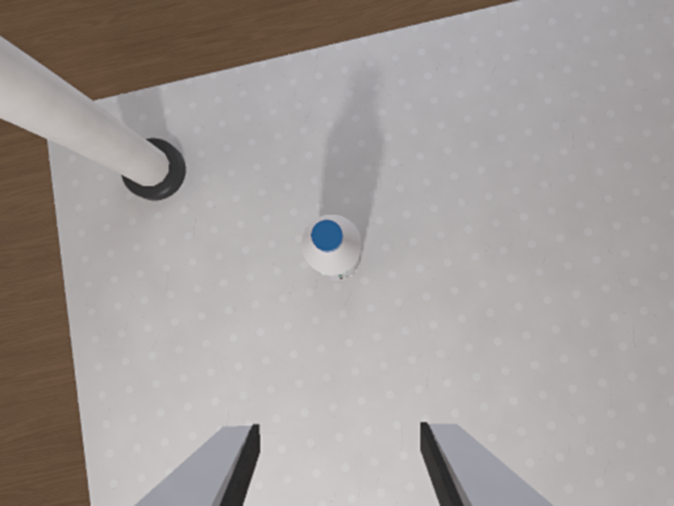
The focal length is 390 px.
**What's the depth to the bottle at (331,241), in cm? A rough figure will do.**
I'd estimate 37 cm.

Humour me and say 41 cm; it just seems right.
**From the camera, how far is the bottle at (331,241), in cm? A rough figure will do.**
Roughly 37 cm from the viewpoint.

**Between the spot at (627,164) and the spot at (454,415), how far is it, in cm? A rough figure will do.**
Close to 42 cm.

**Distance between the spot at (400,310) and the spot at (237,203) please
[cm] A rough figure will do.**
Around 28 cm, point to point.

